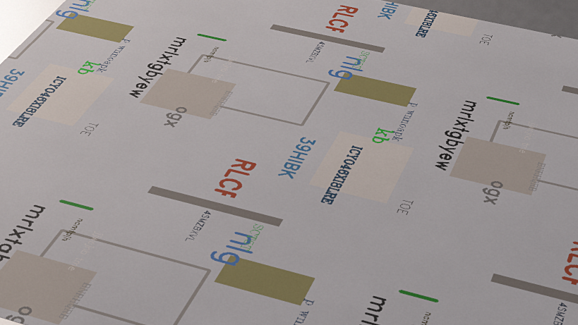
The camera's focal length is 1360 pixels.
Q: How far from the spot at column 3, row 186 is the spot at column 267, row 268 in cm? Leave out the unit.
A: 8.9
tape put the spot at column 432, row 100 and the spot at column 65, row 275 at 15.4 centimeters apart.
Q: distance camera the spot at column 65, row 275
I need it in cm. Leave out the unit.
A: 40.2
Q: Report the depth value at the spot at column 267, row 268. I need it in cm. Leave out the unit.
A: 40.8
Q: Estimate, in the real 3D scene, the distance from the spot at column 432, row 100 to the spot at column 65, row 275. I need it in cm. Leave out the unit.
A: 15.4
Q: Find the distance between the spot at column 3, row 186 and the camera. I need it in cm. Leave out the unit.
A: 43.6
